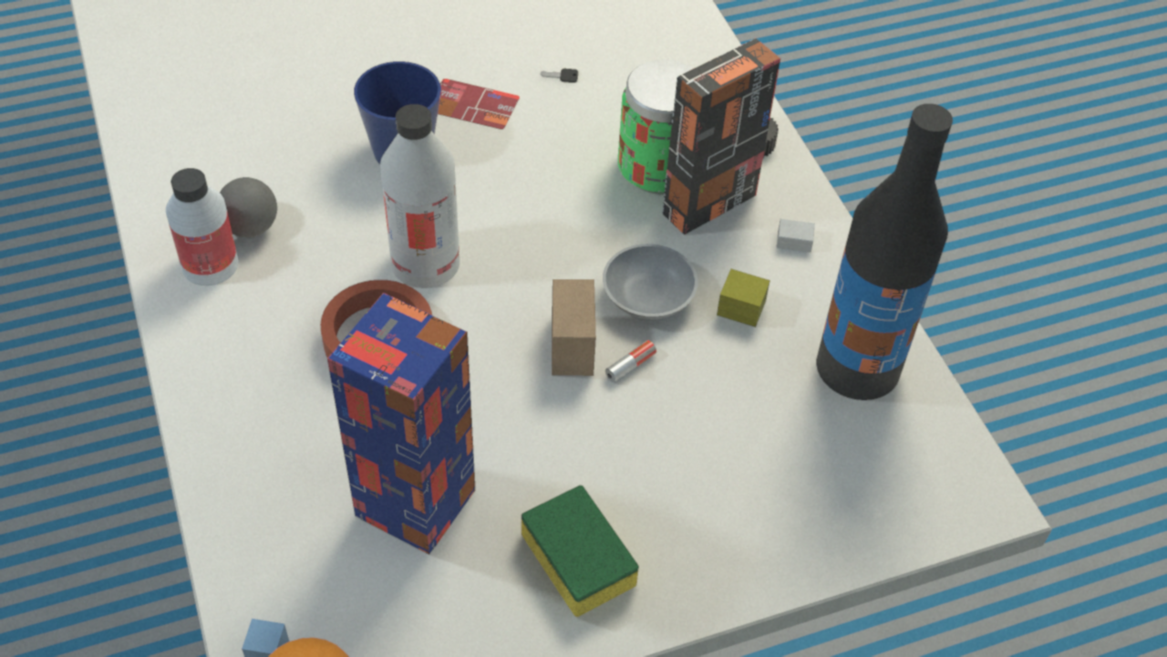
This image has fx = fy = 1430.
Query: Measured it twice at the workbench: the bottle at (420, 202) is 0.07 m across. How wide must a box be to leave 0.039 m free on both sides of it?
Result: That would be 0.148 m.
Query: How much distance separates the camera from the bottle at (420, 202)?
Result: Depth: 1.382 m.
